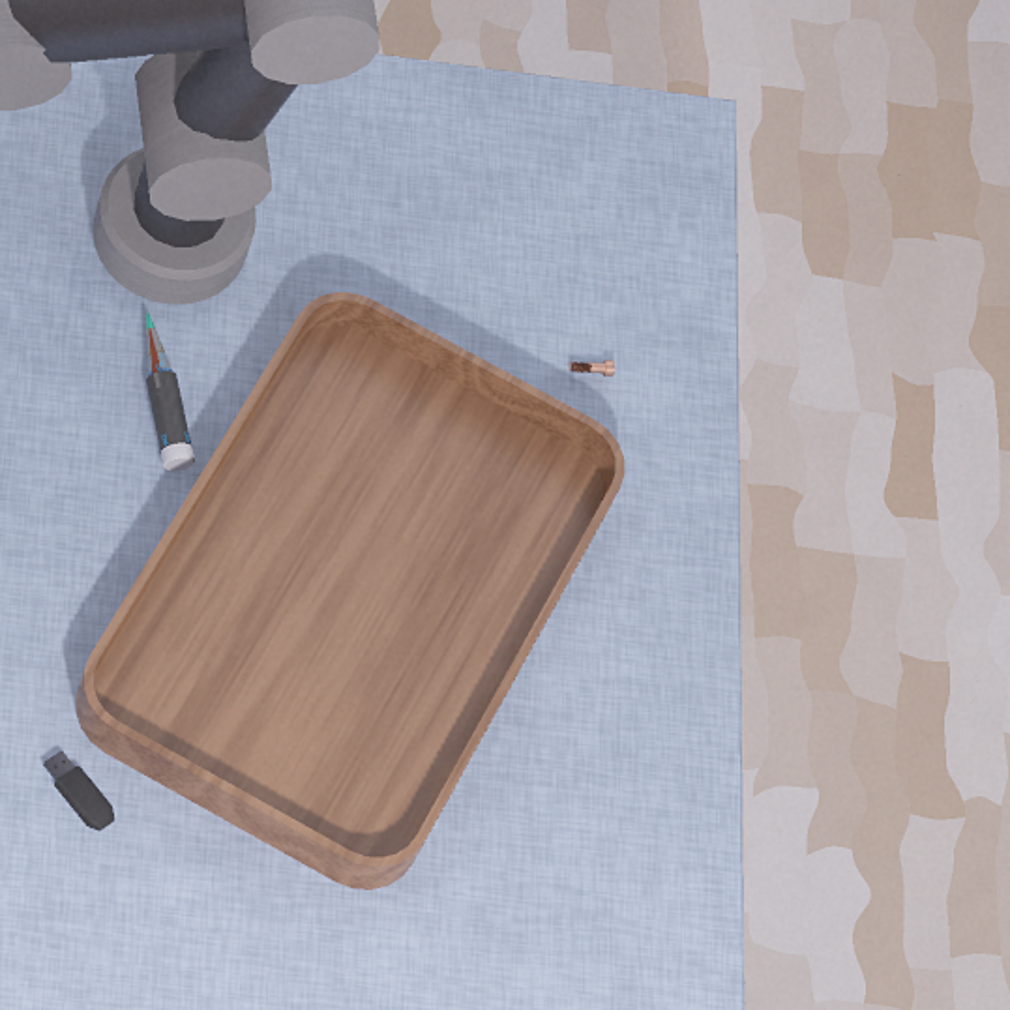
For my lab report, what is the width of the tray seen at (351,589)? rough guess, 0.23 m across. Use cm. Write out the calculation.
Depth ~ 254.3 cm
Endpoints: (188, 497), (514, 678)
Size in the image = sqrt((514 - 188)**2 + (678 - 497)**2) = 373 px
Focal length ~ 4770 px
Actual size = depth * size in the image / focal length = 254.3 * 373 / 4770 = 19.9 cm
